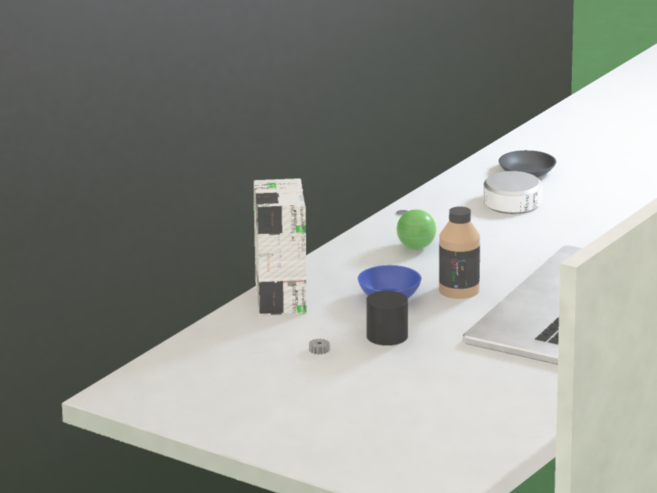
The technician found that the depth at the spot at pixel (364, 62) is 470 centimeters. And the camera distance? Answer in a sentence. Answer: The scene depth at the spot at pixel (364, 62) is 470 centimeters.
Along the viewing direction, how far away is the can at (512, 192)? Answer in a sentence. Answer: The range from the camera to the can at (512, 192) is 425 centimeters.
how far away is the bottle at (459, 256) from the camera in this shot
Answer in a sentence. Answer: The scene depth at the bottle at (459, 256) is 398 centimeters.
